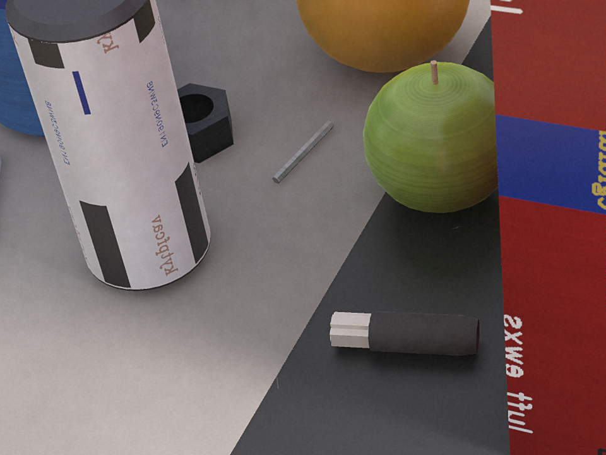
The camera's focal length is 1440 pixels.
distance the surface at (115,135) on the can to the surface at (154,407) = 10.4 centimetres
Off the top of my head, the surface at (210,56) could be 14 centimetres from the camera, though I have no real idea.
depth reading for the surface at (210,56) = 69.7 centimetres
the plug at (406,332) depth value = 53.9 centimetres
